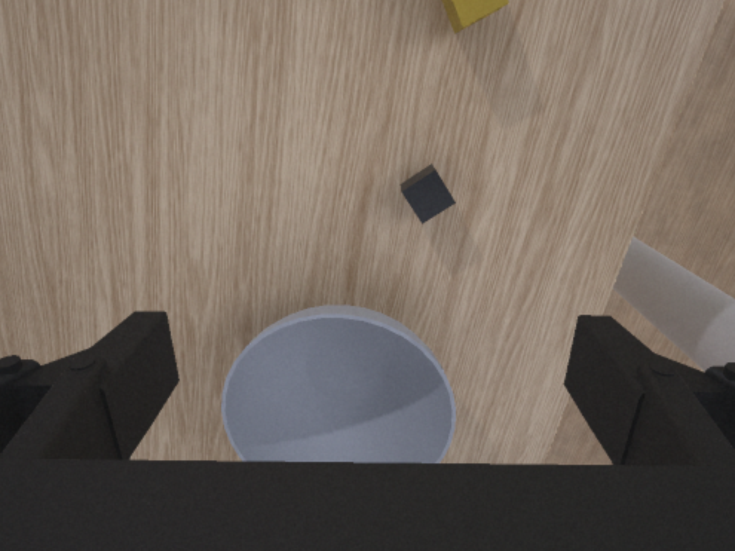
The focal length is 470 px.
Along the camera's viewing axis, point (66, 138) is 0.369 m out.
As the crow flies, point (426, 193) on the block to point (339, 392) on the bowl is 0.207 m.
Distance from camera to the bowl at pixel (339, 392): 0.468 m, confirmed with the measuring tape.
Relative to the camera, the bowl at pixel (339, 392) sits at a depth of 0.468 m.
